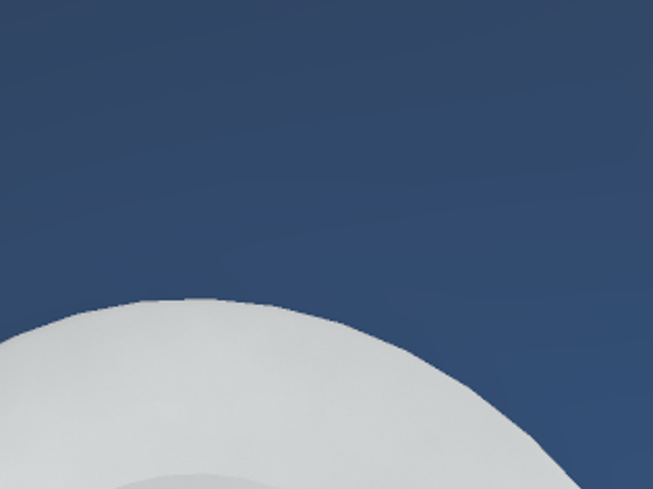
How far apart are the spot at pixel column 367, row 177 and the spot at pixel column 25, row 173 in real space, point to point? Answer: approx 13.3 cm
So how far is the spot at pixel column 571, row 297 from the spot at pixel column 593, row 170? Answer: My estimate is 6.4 cm.
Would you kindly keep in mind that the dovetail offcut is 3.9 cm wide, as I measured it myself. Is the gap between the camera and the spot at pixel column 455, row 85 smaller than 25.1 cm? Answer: No
